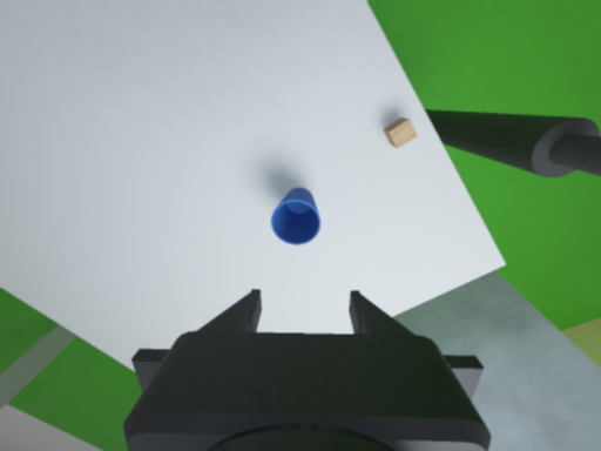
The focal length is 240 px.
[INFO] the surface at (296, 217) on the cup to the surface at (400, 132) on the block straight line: 21.9cm
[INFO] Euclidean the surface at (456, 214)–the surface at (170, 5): 55.9cm
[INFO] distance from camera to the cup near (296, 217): 45.1cm
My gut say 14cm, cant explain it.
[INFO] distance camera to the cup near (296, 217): 45.1cm
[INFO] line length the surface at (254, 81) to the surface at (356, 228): 30.7cm
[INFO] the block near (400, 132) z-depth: 35.5cm
